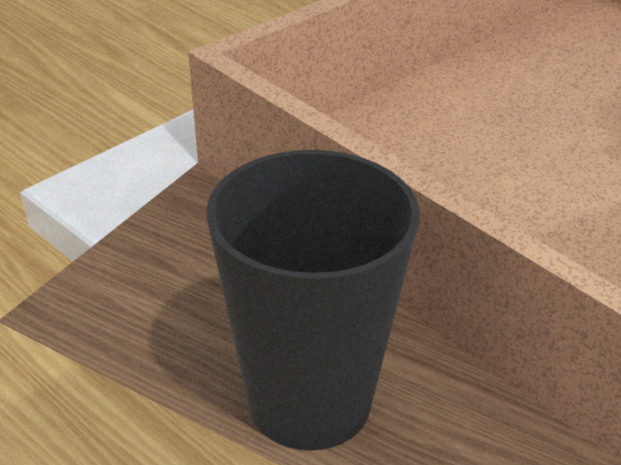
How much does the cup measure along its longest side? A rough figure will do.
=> 13 centimetres.
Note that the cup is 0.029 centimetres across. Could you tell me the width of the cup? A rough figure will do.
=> 0.029 centimetres can't be right. It looks like about 7 centimetres.
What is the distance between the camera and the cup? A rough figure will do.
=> 34 centimetres.
